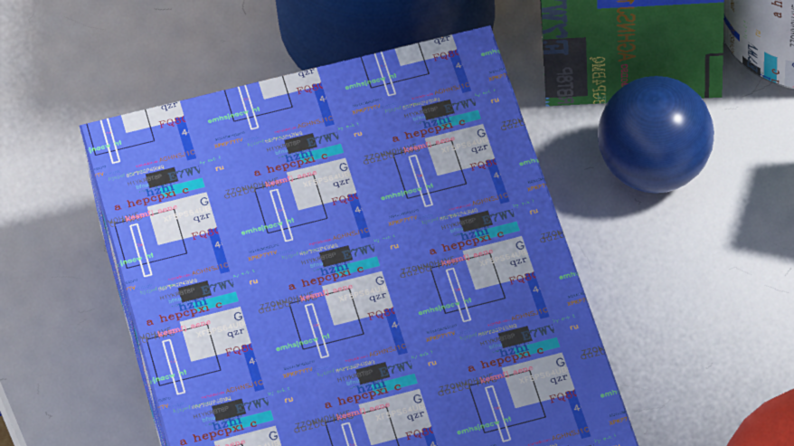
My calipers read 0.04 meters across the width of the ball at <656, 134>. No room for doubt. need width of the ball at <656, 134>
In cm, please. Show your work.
True size ≈ 4.0 cm (your figure)
No estimate is needed, so the answer is 4.0 cm.
